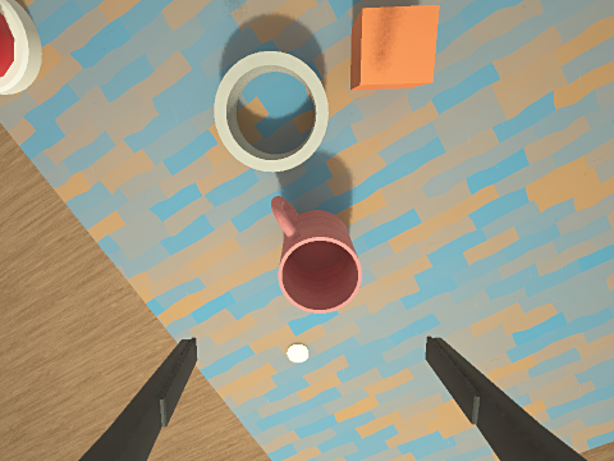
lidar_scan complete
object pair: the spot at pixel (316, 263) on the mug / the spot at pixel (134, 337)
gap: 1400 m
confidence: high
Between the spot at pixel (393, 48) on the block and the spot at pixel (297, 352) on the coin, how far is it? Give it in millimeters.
roughly 331 millimetres
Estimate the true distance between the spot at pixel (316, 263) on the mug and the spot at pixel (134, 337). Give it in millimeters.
Roughly 1365 millimetres. The 1400 m figure must have the wrong number or unit.
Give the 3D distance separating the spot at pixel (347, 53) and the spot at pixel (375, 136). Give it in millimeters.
roughly 80 millimetres
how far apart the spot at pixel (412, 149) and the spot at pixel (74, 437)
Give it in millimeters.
roughly 2040 millimetres
